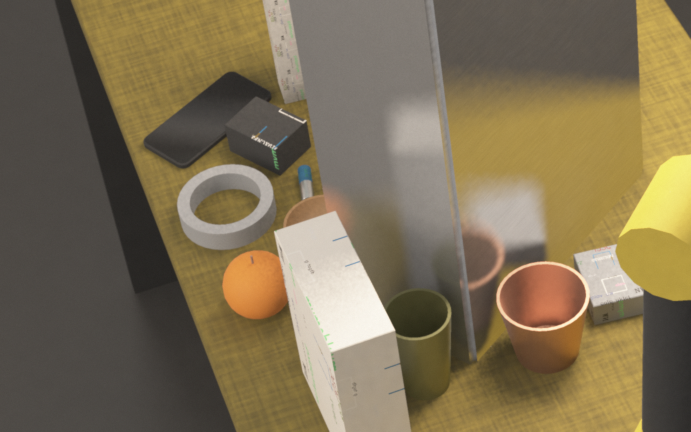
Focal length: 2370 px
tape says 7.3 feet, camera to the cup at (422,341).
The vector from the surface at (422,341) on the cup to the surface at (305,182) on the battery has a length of 1.1 feet.
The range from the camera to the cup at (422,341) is 7.3 feet.
